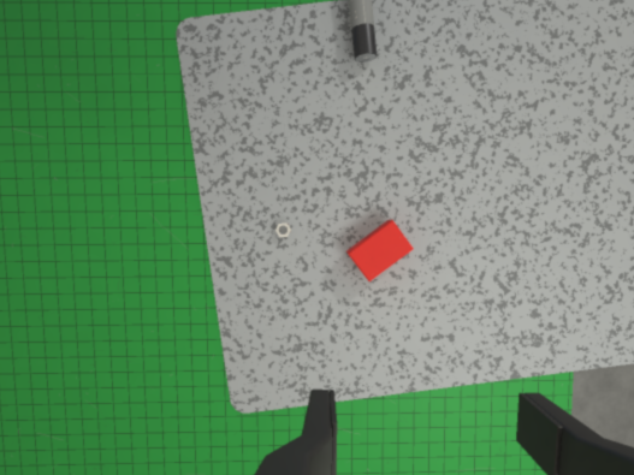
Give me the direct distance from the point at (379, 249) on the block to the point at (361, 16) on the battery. 0.206 meters
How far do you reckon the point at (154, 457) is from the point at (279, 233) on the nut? 0.261 meters
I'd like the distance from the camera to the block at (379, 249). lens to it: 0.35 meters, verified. 0.35 meters
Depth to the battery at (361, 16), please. 0.346 meters
